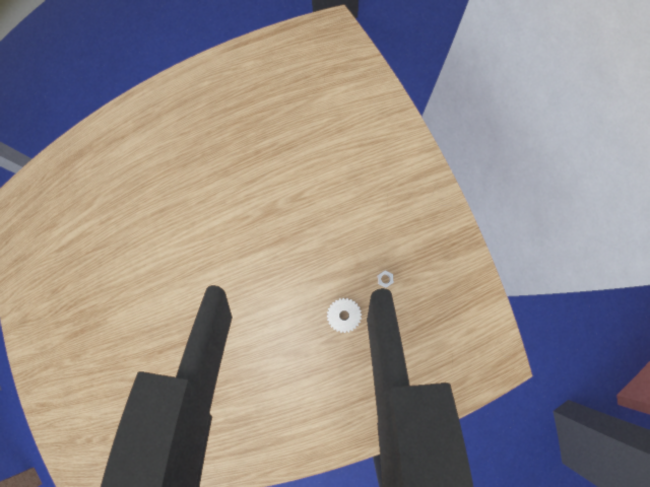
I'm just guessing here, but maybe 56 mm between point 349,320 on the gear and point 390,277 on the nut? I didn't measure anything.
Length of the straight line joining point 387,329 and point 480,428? ~1452 mm.
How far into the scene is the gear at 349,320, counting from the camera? ~389 mm.
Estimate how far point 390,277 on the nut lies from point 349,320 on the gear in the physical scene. ~77 mm.
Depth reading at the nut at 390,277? ~405 mm.
